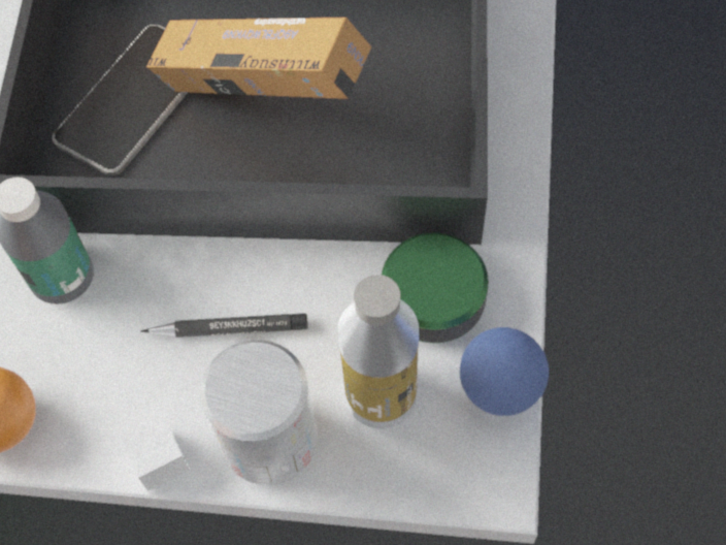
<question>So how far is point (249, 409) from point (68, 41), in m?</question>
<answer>My estimate is 0.46 m.</answer>
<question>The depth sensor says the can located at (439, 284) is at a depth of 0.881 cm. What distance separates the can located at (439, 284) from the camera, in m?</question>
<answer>I think there's been a mix-up: it looks like 0.881 m, not 0.881 cm.</answer>
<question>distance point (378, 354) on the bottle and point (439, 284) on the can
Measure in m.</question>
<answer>Just about 0.149 m.</answer>
